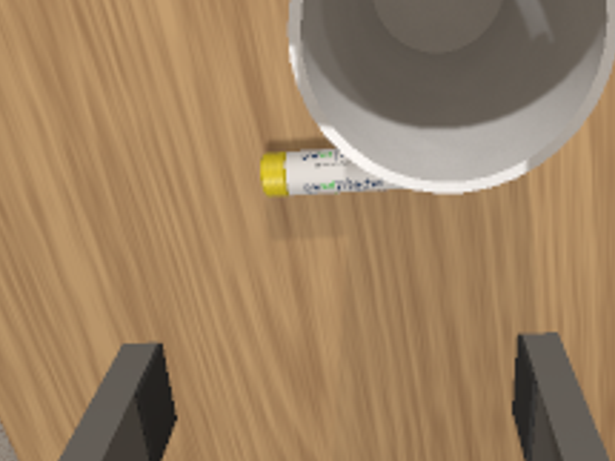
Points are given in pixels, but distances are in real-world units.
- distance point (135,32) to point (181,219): 8 centimeters
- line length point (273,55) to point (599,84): 15 centimeters
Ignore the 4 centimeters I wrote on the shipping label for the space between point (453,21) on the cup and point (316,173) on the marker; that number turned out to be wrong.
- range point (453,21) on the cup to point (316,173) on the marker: 8 centimeters
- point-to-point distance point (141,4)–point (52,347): 17 centimeters
